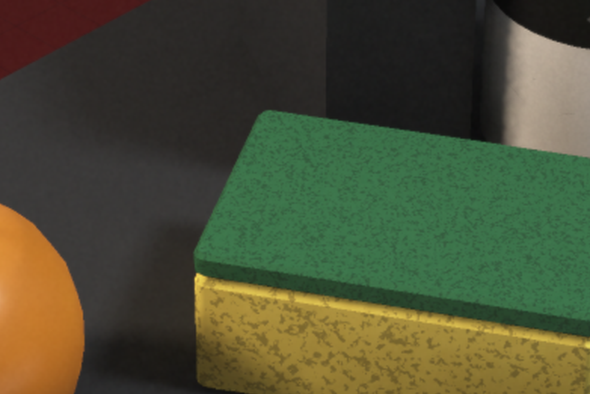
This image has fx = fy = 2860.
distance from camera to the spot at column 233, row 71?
70.8 centimetres.
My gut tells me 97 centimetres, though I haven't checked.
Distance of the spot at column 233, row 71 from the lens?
70.8 centimetres.
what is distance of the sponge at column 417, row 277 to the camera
58.1 centimetres.
